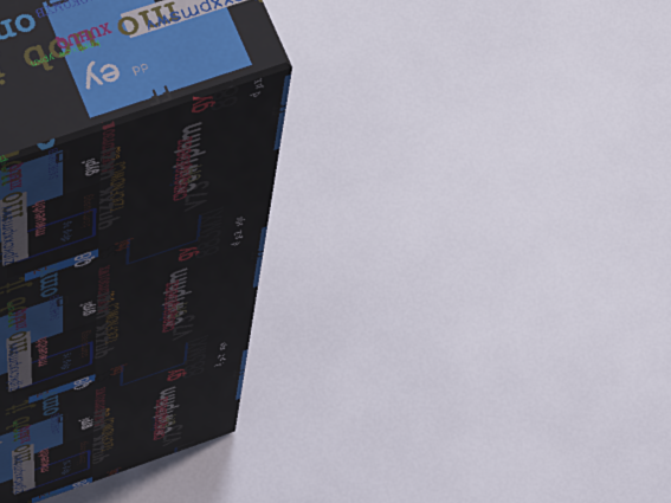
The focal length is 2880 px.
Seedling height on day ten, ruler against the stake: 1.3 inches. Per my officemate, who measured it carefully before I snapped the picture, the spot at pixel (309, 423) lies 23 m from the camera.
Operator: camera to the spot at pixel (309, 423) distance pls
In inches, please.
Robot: It looks closer to 23.4 inches, so I'd double-check that 23 m.
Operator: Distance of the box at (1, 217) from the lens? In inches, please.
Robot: 17.7 inches
